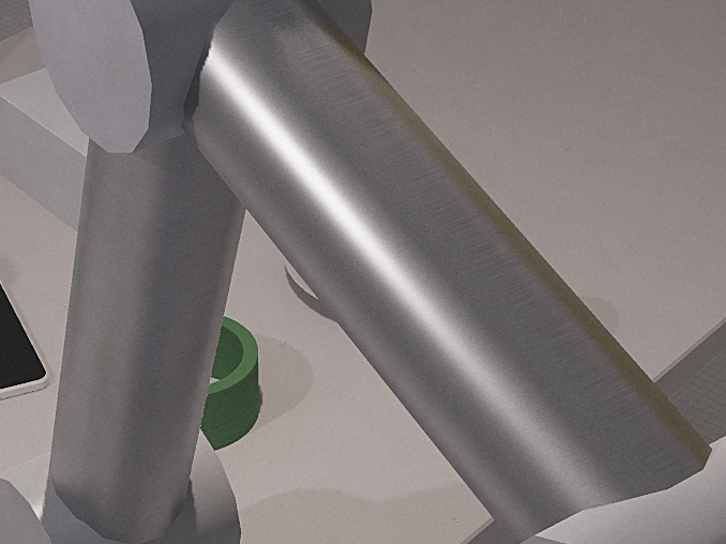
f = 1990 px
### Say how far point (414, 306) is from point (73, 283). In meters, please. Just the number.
0.281

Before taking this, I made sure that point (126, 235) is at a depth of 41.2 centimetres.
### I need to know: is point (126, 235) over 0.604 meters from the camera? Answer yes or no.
No

